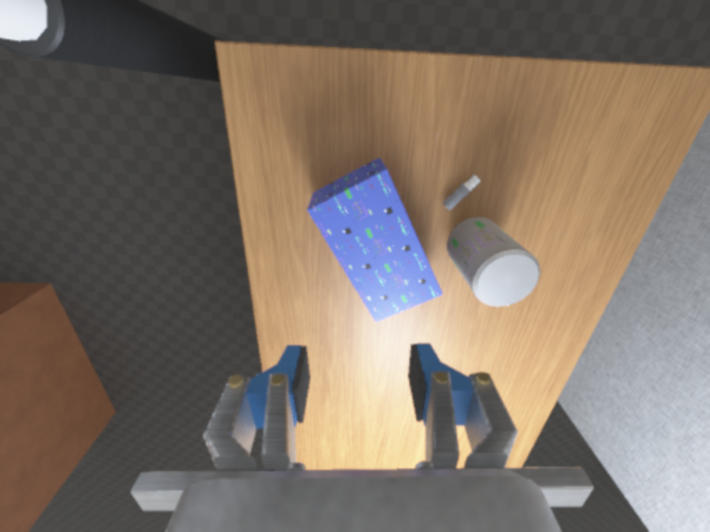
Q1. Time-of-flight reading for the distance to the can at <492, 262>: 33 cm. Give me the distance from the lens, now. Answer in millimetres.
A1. 330 mm

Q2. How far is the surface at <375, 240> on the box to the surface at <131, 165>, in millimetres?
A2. 1054 mm

